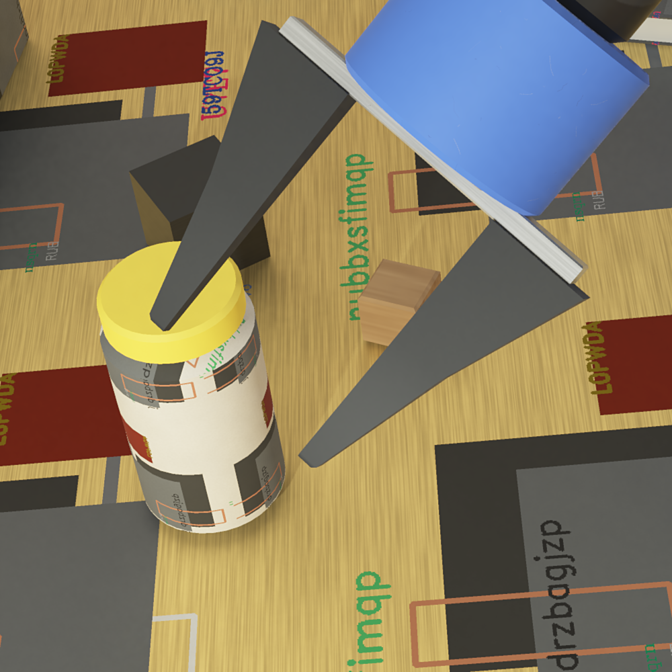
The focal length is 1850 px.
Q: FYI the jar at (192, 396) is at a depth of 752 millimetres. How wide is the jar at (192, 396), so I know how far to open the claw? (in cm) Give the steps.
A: Distance = 75.2 cm (given)
Endpoints: (119, 407), (264, 366)
Span in the image = sqrt((264 - 119)**2 + (407 - 366)**2) = 151 px
Actual span = distance * span in the image / focal length = 75.2 * 151 / 1850 = 6.1 cm
